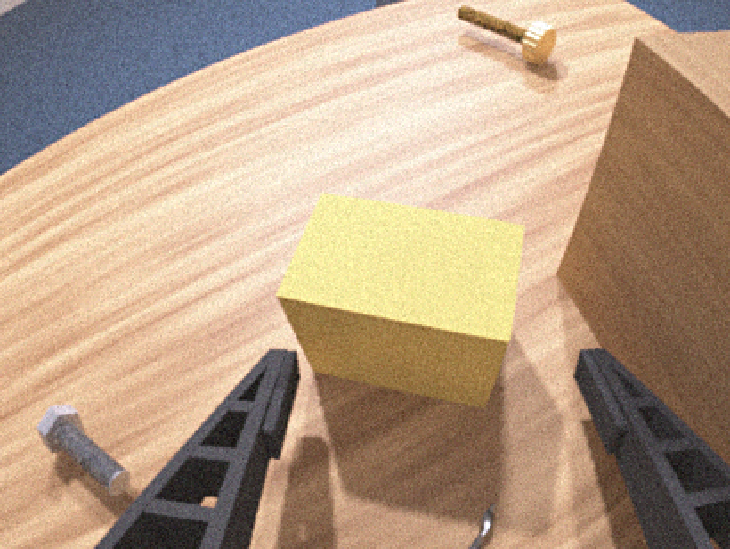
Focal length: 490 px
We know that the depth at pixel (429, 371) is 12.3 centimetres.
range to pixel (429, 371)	12.3 centimetres.
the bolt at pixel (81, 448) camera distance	12.6 centimetres.
